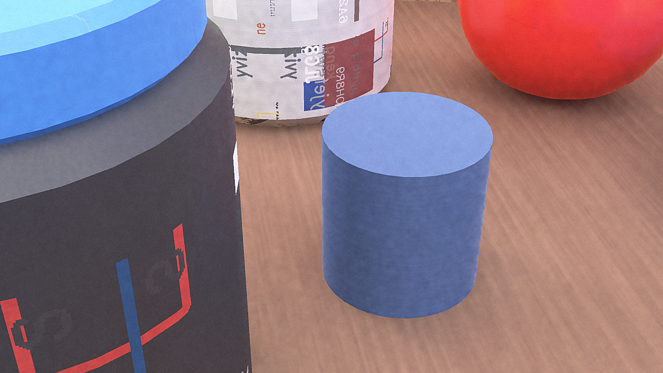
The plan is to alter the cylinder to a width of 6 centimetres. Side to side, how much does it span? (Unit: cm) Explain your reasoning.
Depth ≈ 20.6 cm
Edge pixels: (322, 205), (484, 205)
Size in pixels = 484 - 322 = 162 px
Focal length ≈ 860 px
Real size = depth × size in pixels / focal length = 20.6 × 162 / 860 = 3.9 cm
